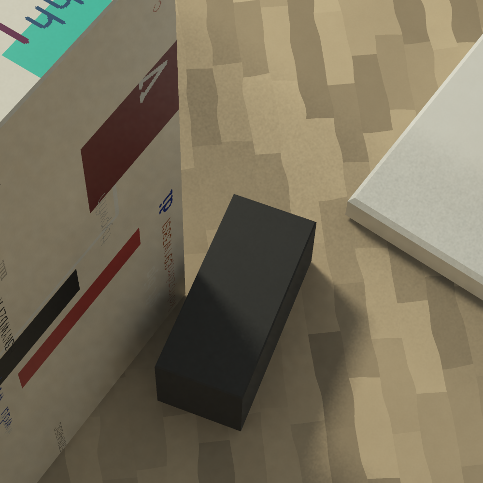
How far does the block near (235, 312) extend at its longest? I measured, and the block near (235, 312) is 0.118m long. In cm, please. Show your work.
True size = 11.8 cm (given)
There's nothing to calculate: the length is 11.8 cm.
